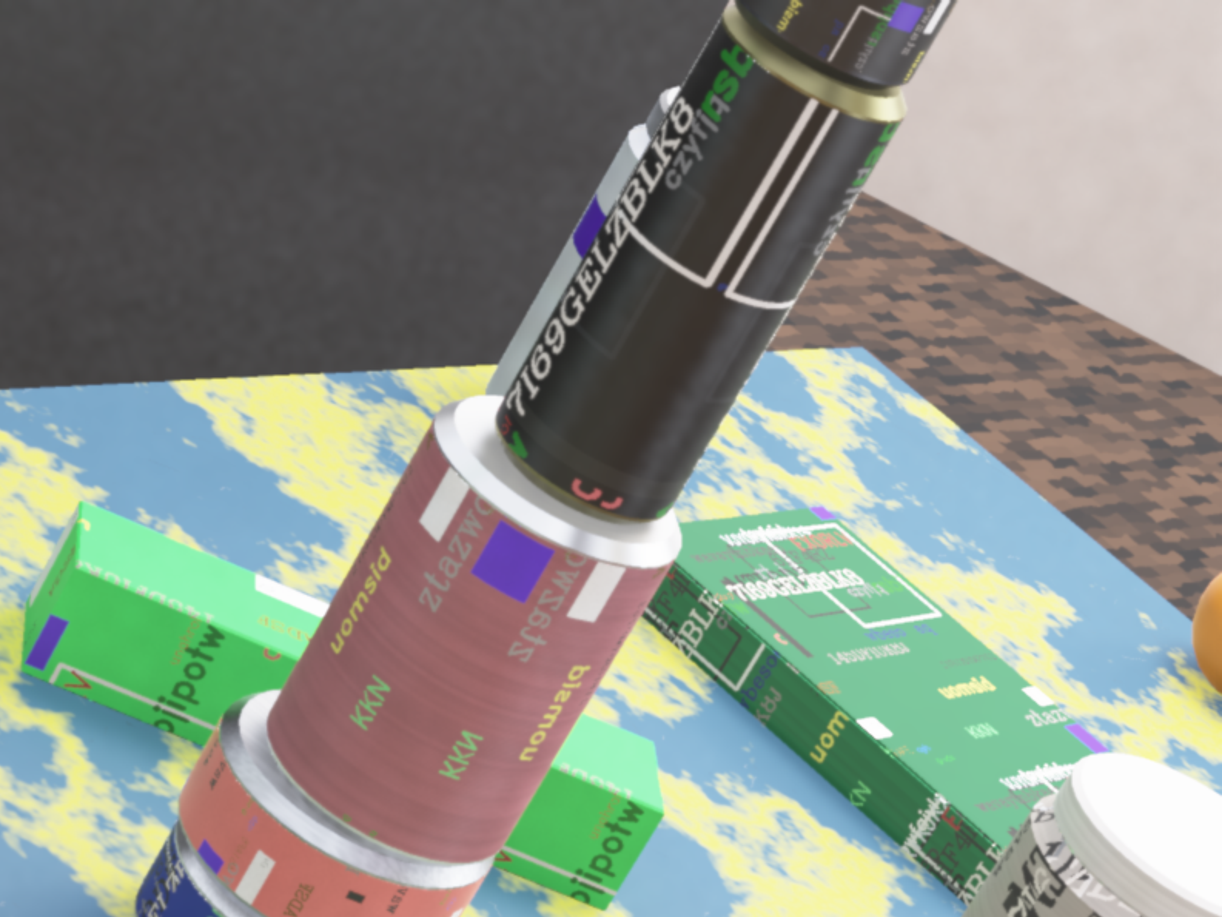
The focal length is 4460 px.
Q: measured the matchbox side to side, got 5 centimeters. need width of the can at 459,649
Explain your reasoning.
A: Depth ~ 118.9 cm
Endpoints: (349, 571), (583, 711)
Size in pixels = sqrt((583 - 349)**2 + (711 - 571)**2) = 273 px
Actual size = depth * size in pixels / focal length = 118.9 * 273 / 4460 = 7.3 cm
